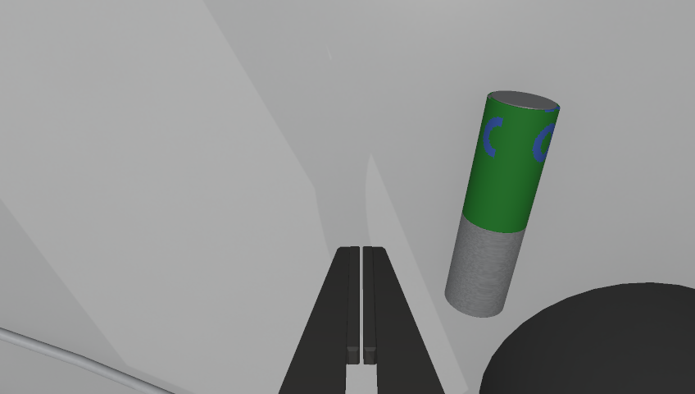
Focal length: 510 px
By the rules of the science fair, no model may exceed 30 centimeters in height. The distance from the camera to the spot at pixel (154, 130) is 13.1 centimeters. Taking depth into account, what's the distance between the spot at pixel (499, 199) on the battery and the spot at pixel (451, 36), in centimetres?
3.9
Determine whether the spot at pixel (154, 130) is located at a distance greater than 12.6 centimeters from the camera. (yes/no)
yes
